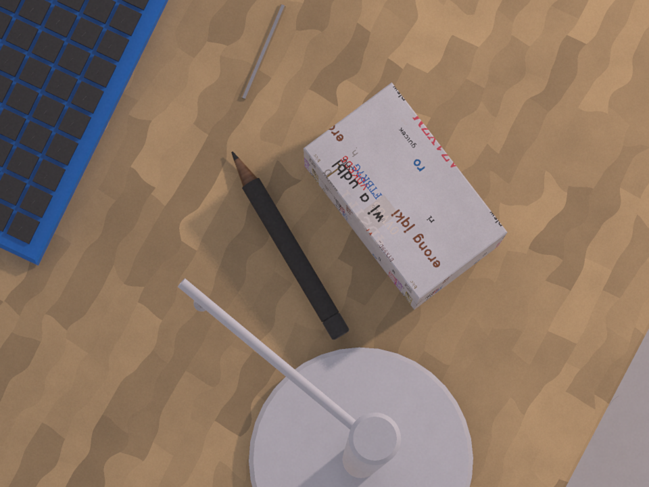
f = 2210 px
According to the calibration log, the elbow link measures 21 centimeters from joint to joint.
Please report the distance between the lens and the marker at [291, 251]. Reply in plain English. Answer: The camera is 144 centimeters from the marker at [291, 251].
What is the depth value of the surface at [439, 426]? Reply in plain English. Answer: Its depth is about 142 centimeters.
